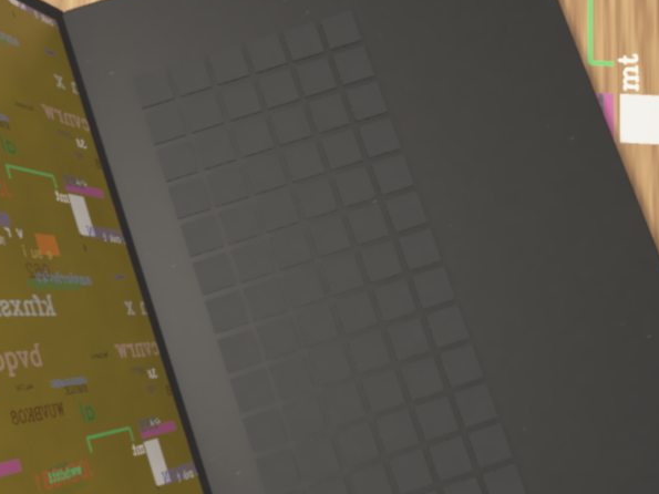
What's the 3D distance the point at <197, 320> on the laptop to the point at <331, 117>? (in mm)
116 mm
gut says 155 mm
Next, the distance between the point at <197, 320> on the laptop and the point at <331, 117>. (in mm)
116 mm
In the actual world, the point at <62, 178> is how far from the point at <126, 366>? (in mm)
84 mm
